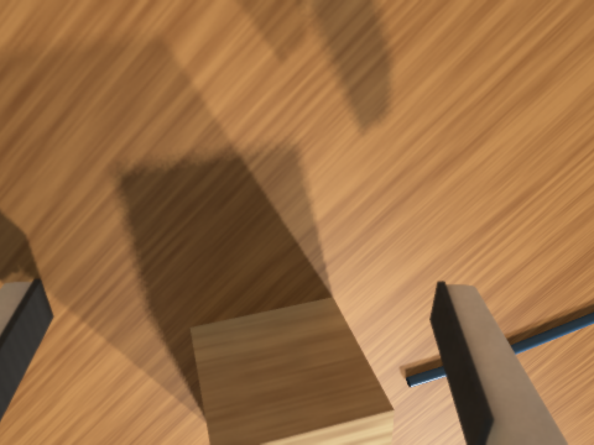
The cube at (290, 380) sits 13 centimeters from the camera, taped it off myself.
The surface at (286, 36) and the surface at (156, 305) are 7 centimeters apart.
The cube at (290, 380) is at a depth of 13 centimeters.
